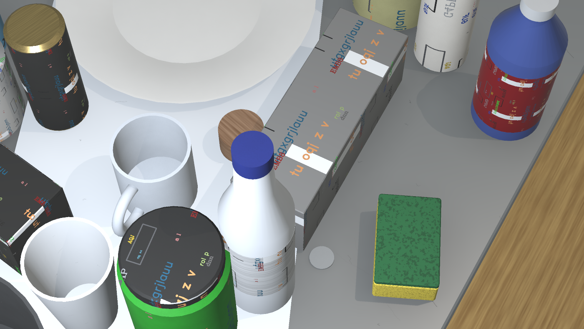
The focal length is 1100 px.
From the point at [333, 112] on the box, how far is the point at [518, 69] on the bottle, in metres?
0.16 metres.
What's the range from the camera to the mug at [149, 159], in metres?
1.03 metres.
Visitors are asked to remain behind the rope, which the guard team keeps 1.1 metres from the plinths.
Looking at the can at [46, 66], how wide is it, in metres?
0.05 metres.
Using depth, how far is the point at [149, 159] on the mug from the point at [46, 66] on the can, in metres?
0.14 metres.
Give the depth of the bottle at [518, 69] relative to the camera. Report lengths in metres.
0.94 metres.
